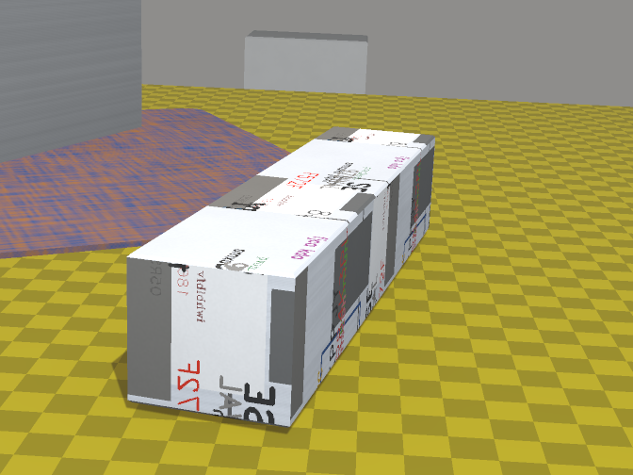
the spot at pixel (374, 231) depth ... 317 mm.
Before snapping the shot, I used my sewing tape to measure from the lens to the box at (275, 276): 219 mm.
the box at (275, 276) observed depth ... 219 mm.
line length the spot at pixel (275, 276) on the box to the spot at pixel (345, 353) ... 62 mm.
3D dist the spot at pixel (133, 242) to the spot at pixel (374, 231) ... 101 mm.
